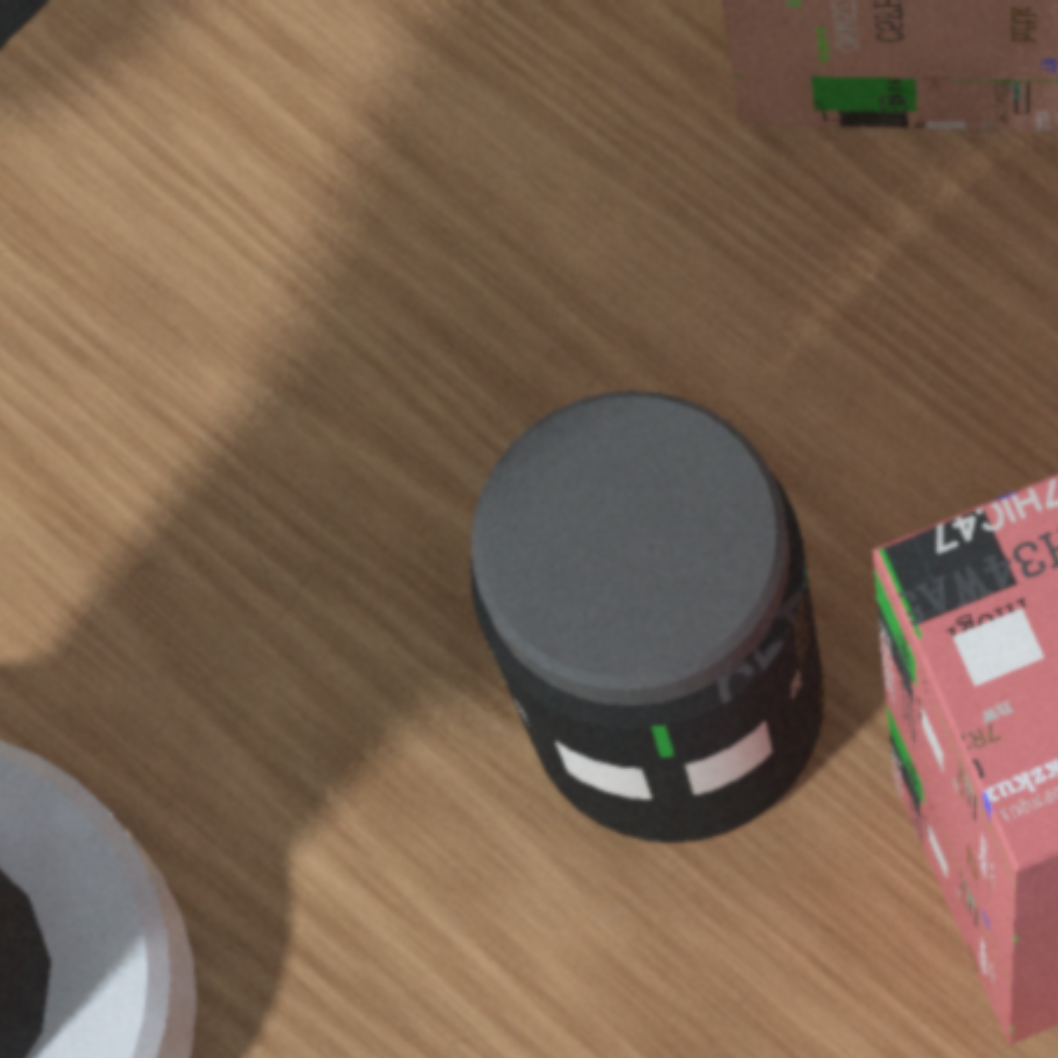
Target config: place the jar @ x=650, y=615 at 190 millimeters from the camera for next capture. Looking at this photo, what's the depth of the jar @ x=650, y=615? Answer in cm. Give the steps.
Physical size ≈ 6.6 cm
Endpoints: (504, 682), (803, 549)
Size in pixels = sqrt((803 - 504)^2 + (682 - 549)^2) = 327 px
Focal length ≈ 3580 px
Depth = focal length * physical size / size in pixels = 3580 * 6.6 / 327 = 72.3 cm
